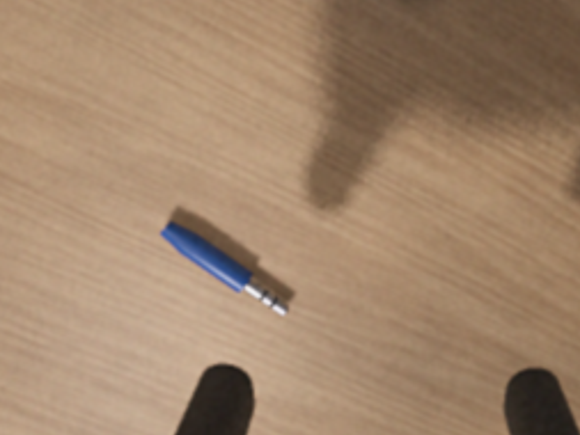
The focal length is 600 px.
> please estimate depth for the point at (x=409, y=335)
17.1 cm.
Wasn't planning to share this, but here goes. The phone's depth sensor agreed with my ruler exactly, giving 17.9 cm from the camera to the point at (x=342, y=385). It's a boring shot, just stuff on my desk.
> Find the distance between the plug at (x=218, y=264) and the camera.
16.1 cm.
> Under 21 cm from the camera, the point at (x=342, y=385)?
Yes.
